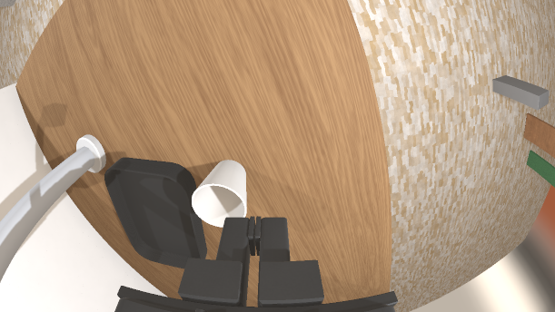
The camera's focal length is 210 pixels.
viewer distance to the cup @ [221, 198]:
367mm
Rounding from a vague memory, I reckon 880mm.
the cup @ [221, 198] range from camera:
367mm
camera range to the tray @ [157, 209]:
430mm
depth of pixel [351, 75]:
303mm
